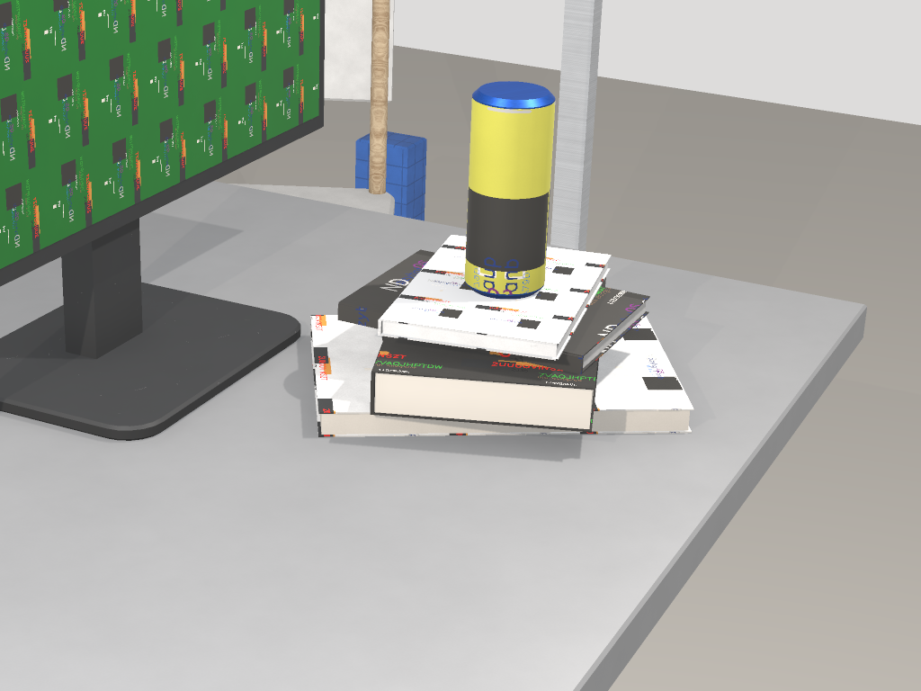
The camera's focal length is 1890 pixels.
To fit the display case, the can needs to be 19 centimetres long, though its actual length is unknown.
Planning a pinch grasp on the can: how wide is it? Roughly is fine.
Around 5 centimetres.
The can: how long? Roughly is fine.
Around 14 centimetres.
